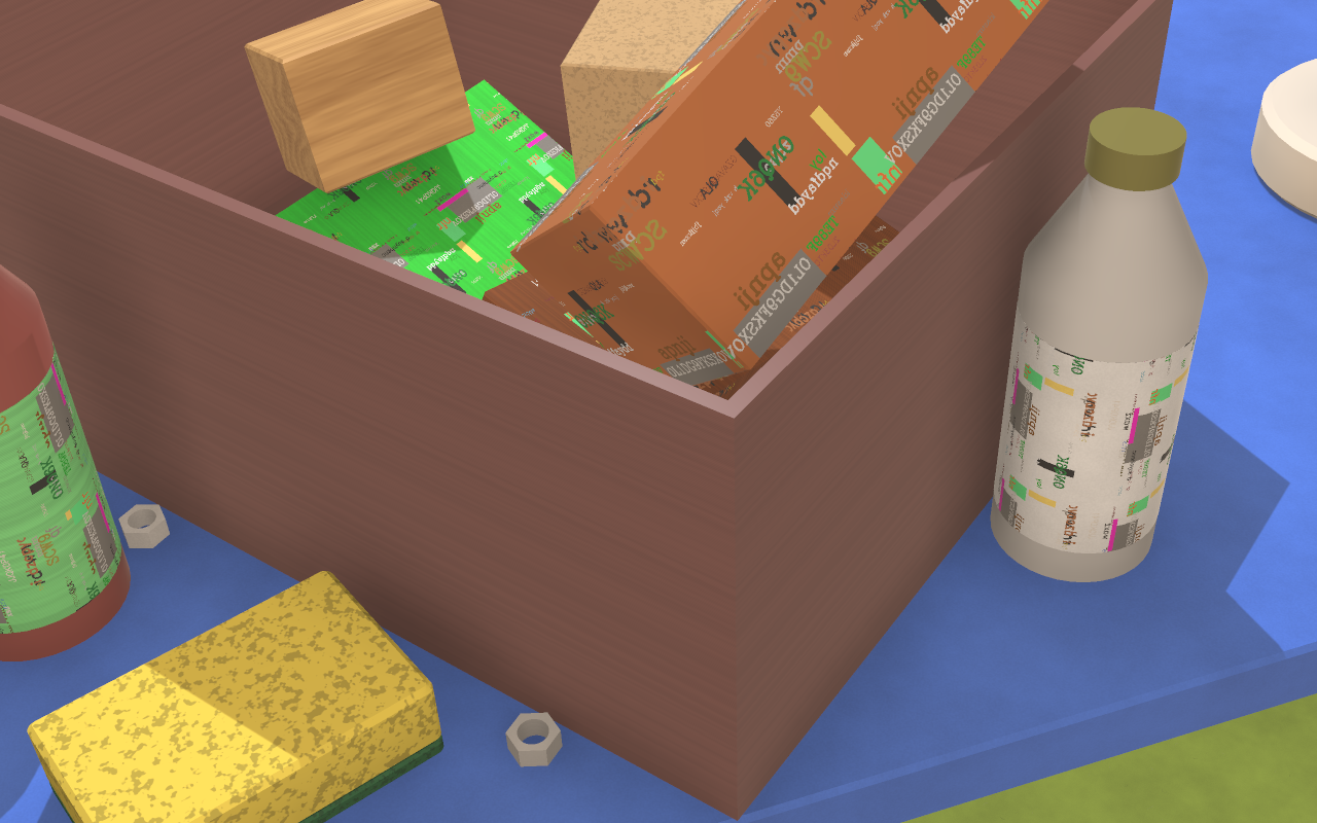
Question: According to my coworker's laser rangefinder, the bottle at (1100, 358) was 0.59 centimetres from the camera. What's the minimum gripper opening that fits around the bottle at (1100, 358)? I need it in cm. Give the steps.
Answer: 0.59 centimetres can't be right, so I'll go by the picture.
Depth ~ 56.0 cm
Endpoints: (1015, 325), (1190, 362)
Apparent span = sqrt((1190 - 1015)**2 + (362 - 325)**2) = 179 px
Focal length ~ 1650 px
Actual span = depth * apparent span / focal length = 56.0 * 179 / 1650 = 6.1 cm
